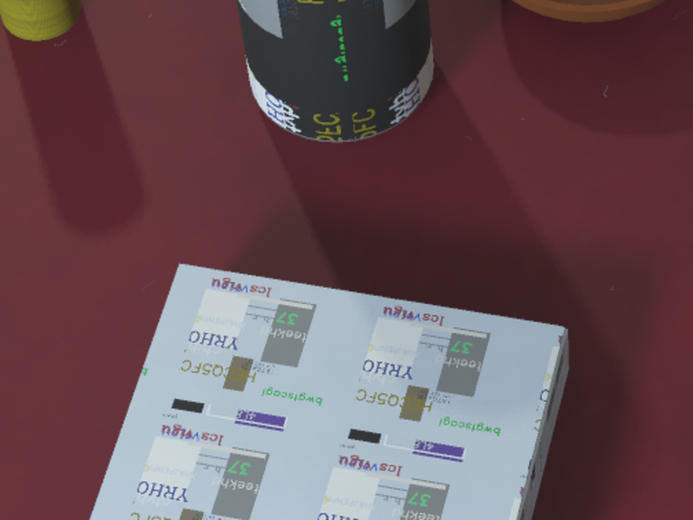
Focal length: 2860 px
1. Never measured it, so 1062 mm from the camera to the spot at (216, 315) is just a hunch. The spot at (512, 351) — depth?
929 mm.
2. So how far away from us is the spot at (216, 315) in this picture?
946 mm.
